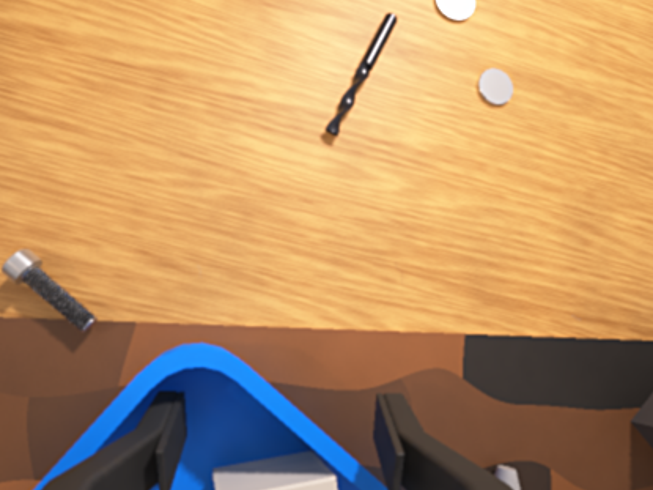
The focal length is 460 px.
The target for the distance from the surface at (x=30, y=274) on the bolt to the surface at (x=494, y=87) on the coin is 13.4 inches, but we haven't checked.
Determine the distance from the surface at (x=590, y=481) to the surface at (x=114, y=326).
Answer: roughly 8.8 inches
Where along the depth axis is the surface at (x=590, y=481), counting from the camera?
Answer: roughly 8.7 inches
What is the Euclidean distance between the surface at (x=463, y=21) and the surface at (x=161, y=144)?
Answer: roughly 6.6 inches
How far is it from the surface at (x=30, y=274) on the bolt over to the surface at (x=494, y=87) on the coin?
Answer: roughly 9 inches
